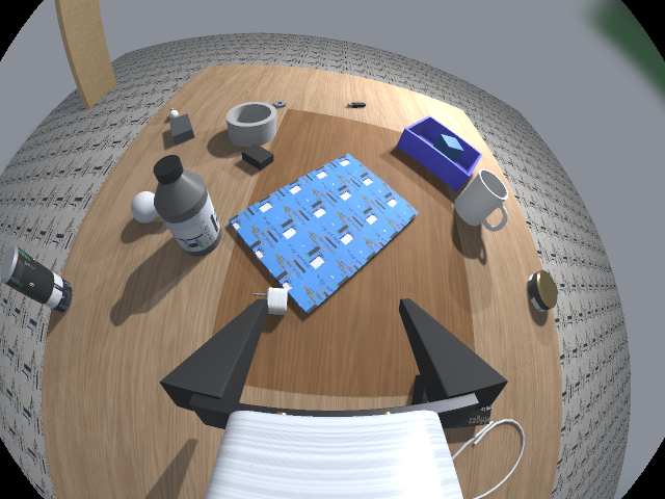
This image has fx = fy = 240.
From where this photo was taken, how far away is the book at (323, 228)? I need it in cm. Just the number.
33.2
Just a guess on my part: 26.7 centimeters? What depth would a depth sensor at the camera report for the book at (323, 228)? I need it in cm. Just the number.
33.2
